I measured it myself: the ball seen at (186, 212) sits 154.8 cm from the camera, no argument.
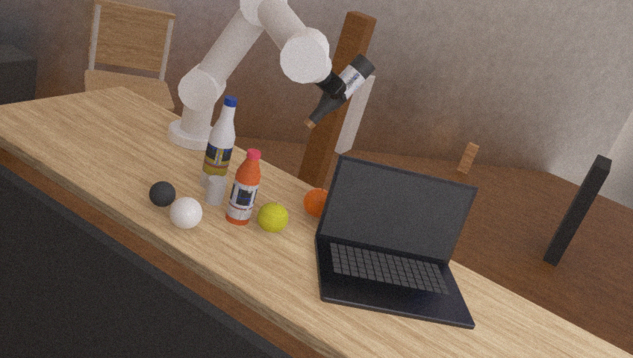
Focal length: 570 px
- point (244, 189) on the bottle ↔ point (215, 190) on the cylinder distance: 13.4 cm
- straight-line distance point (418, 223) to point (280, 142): 392.2 cm
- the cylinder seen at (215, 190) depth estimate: 172.9 cm
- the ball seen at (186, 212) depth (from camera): 154.8 cm
